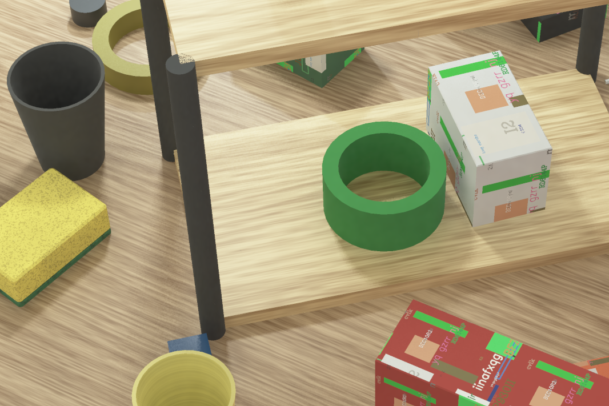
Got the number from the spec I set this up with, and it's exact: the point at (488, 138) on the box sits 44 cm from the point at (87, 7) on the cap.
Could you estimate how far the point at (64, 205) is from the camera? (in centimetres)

138.8 cm

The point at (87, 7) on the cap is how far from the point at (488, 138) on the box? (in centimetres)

44 cm

